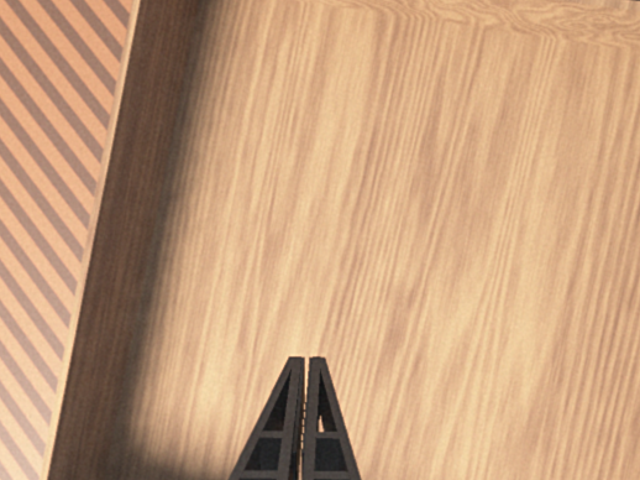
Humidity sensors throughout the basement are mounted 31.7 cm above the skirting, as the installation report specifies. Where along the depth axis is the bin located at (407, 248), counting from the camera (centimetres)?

31.3

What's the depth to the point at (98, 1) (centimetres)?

35.3

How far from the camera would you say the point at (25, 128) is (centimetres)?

36.3

